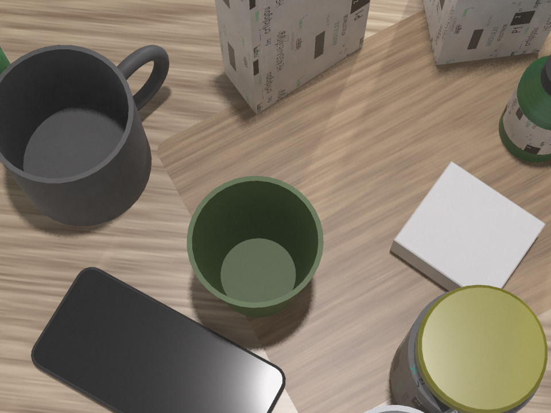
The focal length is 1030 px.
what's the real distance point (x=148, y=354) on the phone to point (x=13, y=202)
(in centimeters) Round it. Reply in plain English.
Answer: They're about 14 centimeters apart.
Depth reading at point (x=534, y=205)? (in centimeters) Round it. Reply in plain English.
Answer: I'd estimate 68 centimeters.
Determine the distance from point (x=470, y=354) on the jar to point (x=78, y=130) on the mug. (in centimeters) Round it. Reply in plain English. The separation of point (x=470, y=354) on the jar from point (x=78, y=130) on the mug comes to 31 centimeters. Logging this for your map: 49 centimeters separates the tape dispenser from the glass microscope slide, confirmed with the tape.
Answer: Straight line: 31 centimeters.
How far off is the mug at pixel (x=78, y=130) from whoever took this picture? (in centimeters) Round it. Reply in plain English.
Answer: It's 69 centimeters away.
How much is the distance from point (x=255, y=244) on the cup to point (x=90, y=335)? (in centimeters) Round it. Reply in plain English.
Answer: Straight line: 12 centimeters.
